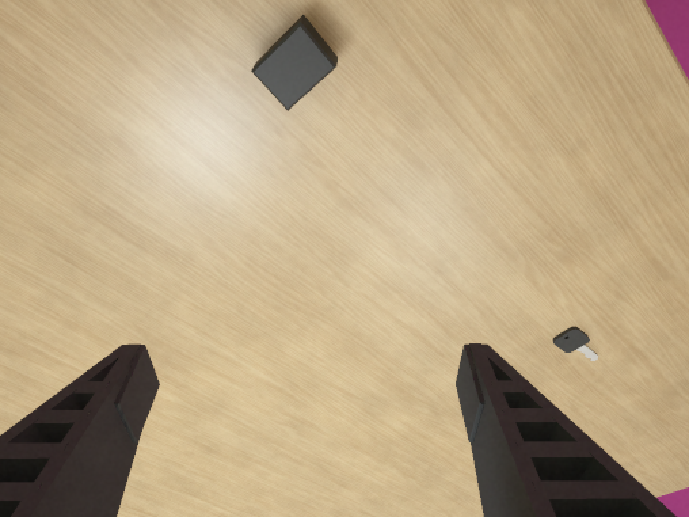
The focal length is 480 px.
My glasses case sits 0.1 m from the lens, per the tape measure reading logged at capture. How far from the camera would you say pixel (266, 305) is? Roughly 0.41 m
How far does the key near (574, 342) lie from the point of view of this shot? Roughly 0.42 m
